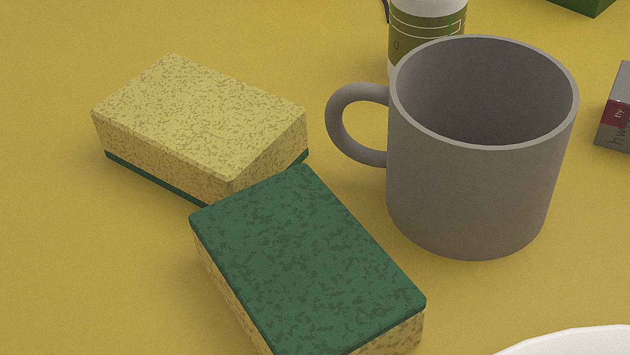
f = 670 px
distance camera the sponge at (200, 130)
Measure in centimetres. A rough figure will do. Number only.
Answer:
38
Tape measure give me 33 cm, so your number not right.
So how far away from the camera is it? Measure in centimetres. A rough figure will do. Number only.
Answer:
33
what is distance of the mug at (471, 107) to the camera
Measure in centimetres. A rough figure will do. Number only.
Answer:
34
